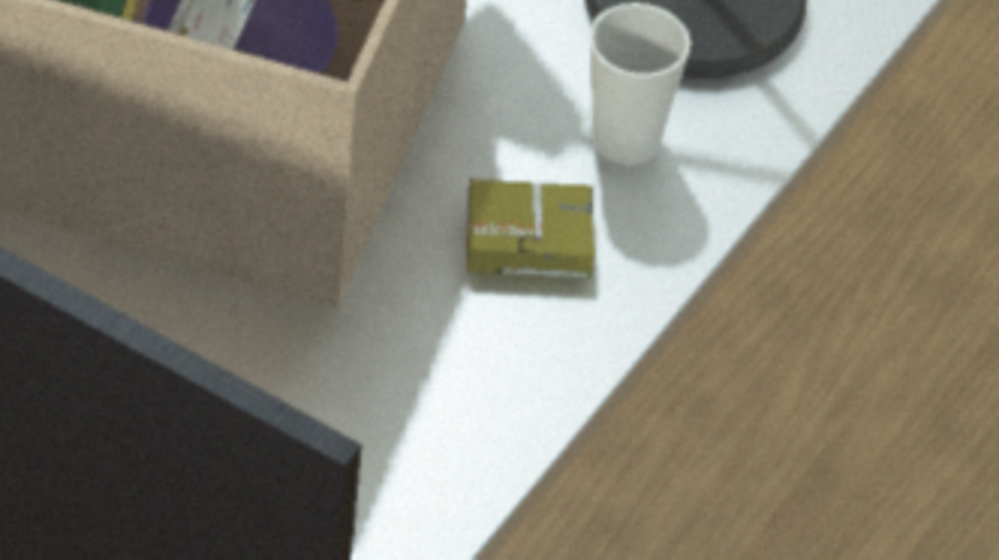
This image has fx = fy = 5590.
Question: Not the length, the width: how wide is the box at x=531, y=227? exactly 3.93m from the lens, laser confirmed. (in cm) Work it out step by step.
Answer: Distance from the camera ≈ 393.0 cm (from the question)
Edges: (469, 225), (595, 231)
Size in the image = √((595 − 469)² + (231 − 225)²) = 126 px
Actual size = distance from the camera × size in the image / focal length = 393.0 × 126 / 5590 = 8.9 cm
